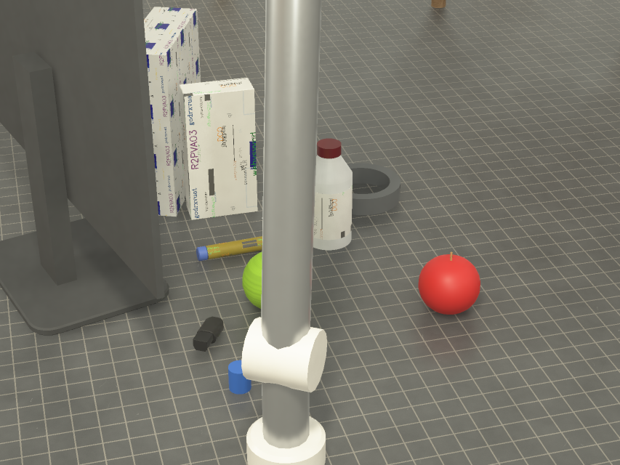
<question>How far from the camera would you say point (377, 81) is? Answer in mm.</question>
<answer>1940 mm.</answer>
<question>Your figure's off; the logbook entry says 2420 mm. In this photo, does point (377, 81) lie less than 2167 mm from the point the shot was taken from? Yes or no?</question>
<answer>No.</answer>
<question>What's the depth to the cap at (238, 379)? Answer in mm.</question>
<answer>1514 mm.</answer>
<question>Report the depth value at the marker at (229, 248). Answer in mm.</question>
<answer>1811 mm.</answer>
